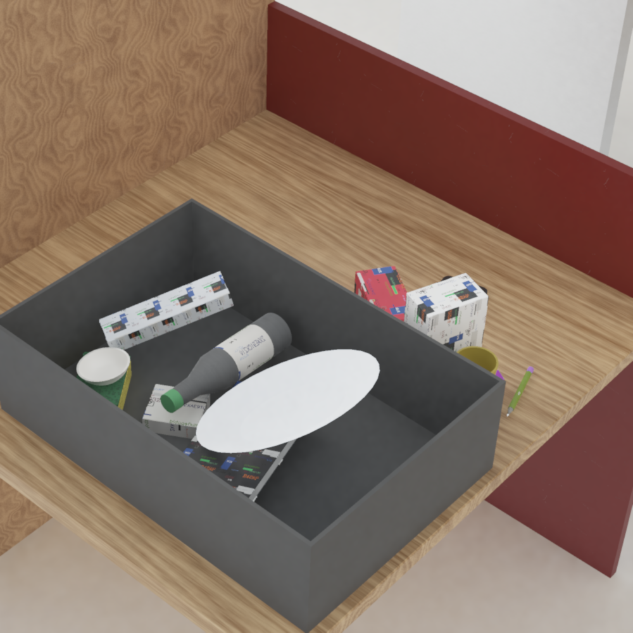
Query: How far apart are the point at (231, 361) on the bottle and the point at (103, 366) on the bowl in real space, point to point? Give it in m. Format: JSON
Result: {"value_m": 0.19}
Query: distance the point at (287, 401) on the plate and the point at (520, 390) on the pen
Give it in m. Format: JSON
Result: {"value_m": 0.42}
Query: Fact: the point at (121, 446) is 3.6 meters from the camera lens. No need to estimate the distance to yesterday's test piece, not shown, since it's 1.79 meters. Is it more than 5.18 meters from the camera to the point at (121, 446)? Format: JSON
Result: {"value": false}
